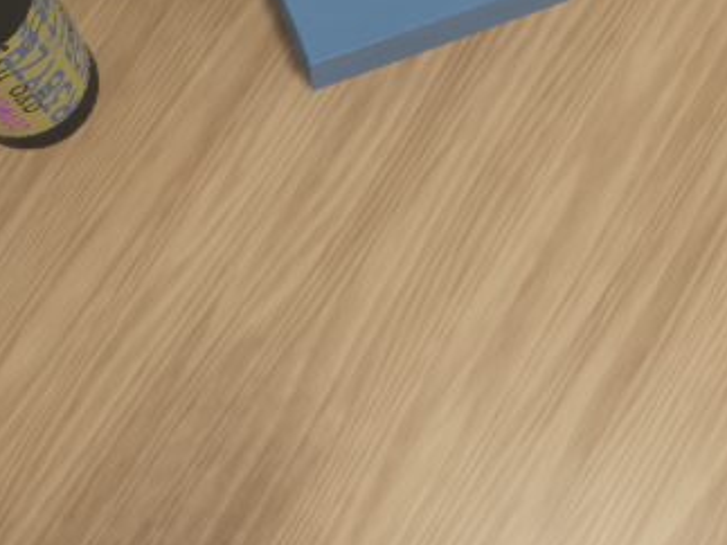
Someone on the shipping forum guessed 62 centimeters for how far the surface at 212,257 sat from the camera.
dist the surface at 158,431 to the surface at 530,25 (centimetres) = 20.1
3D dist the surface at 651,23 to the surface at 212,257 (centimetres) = 18.5
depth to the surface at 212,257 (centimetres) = 39.1
